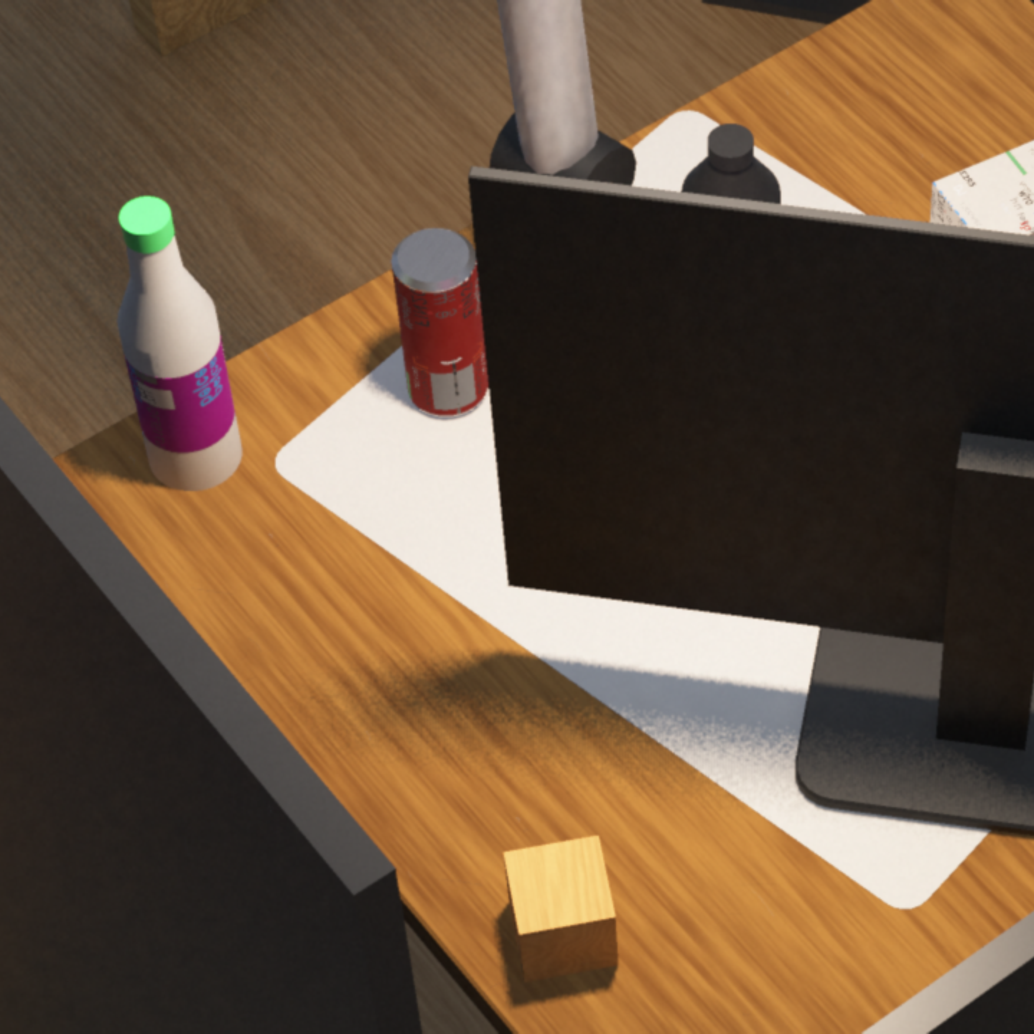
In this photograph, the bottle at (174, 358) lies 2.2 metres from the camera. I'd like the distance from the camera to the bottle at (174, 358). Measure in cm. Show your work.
Depth = 220.0 cm (from the question)
No estimate is needed, so the answer is 220.0 cm.
